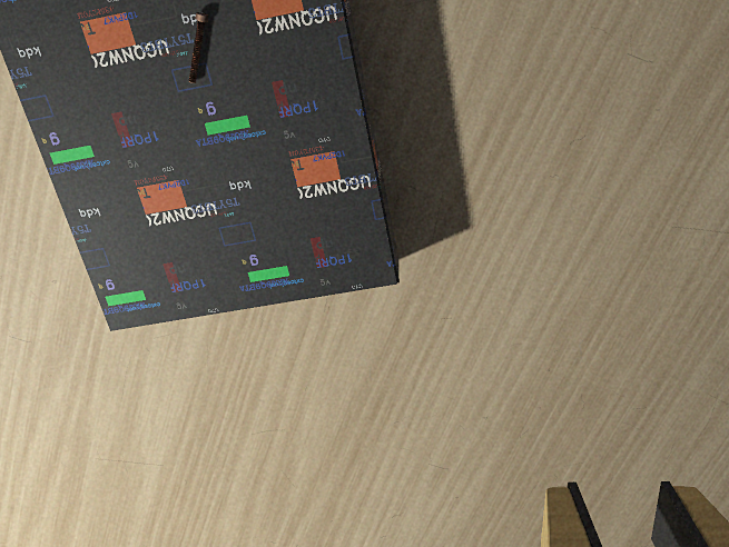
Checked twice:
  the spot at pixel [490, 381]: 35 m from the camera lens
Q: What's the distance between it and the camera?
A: That 35 m doesn't fit this picture. I'd estimate 35.2 centimetres.
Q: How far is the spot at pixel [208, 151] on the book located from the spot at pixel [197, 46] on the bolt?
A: Approximately 4.1 centimetres
